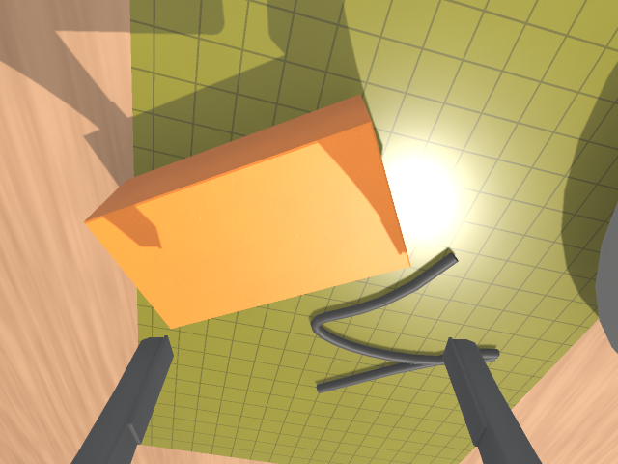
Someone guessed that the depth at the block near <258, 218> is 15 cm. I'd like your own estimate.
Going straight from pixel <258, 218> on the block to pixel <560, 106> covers 11 cm.
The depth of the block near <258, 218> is 12 cm.
